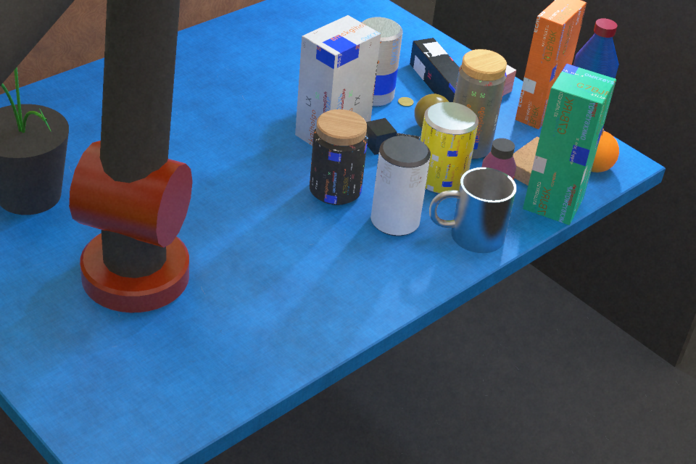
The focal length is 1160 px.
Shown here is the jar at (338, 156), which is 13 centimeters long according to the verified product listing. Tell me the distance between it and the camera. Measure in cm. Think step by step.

True size ≈ 13.0 cm (given)
Endpoints: (335, 204), (342, 109)
Size in pixels = √((342 - 335)² + (204 - 109)²) = 95 px
Depth = focal length · true size / size in pixels = 1160 · 13.0 / 95 = 158.7 cm
